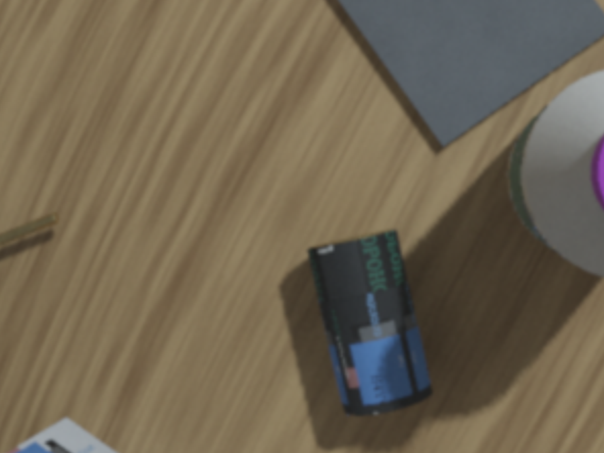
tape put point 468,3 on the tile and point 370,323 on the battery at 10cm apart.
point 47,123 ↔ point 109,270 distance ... 5cm
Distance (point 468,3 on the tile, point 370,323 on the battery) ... 10cm
